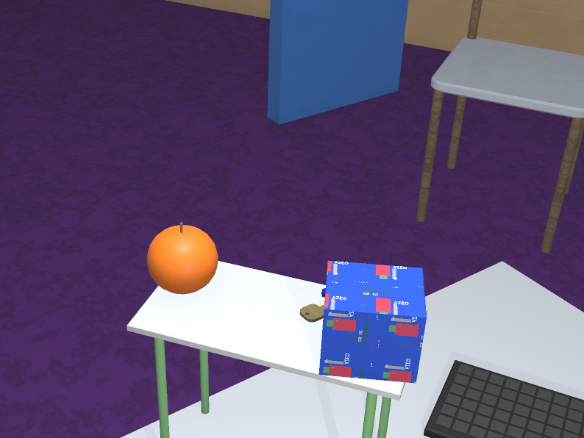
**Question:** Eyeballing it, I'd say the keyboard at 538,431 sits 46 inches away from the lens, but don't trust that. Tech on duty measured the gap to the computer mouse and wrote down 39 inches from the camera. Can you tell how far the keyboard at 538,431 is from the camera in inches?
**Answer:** 37

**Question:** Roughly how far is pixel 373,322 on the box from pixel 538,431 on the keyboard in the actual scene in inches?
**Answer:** 14.2

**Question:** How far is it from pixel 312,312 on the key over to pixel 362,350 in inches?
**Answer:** 3.9

